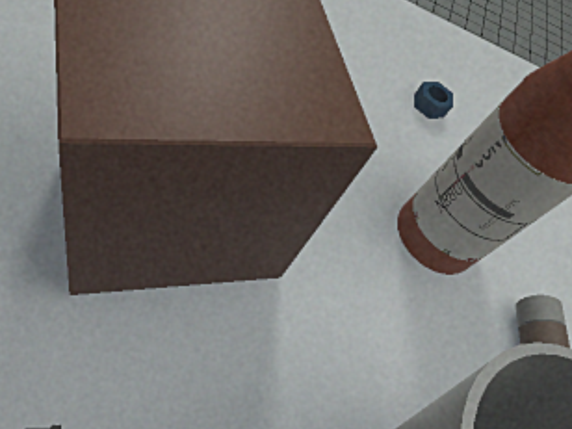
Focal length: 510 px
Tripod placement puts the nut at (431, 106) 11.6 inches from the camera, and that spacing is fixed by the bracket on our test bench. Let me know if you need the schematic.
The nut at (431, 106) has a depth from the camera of 11.6 inches.
